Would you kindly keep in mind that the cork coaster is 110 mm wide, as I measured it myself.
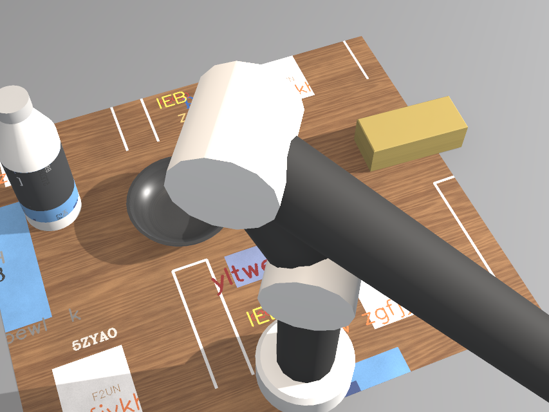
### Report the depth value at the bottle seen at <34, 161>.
648 mm

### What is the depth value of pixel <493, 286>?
465 mm

